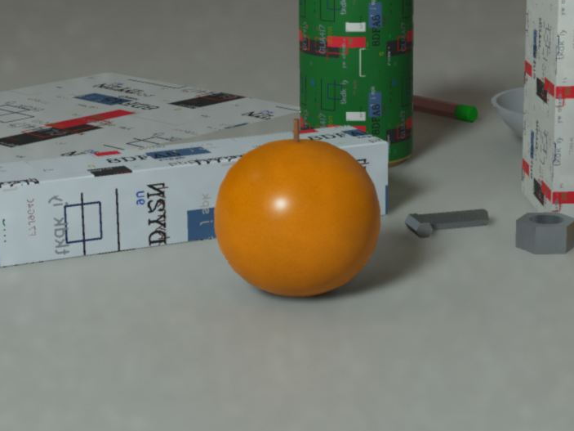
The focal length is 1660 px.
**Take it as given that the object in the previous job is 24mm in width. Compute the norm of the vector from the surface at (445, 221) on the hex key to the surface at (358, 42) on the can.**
146mm

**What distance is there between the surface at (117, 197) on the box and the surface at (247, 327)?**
132mm

